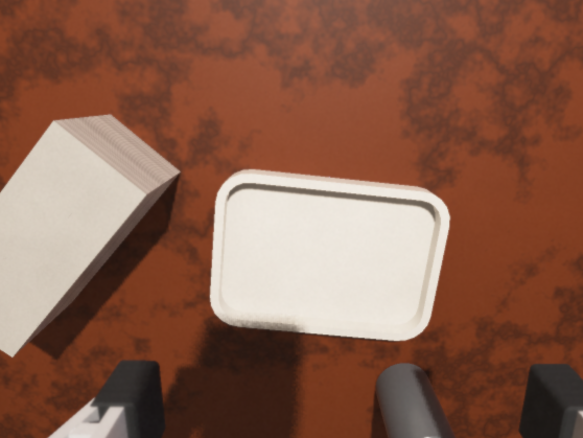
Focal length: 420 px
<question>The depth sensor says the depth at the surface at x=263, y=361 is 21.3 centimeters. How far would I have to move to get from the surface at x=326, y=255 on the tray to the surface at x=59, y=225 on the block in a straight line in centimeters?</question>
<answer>10.7</answer>
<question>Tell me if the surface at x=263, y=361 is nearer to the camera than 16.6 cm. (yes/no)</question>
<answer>No</answer>
